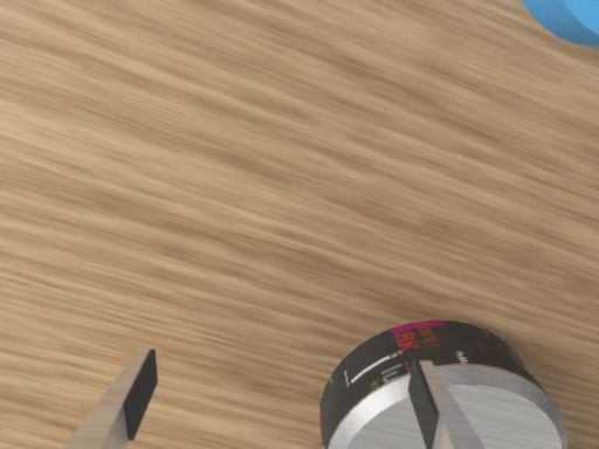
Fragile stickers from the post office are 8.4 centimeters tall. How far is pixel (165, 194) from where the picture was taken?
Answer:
15.1 centimeters.
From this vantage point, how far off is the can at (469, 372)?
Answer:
14.2 centimeters.
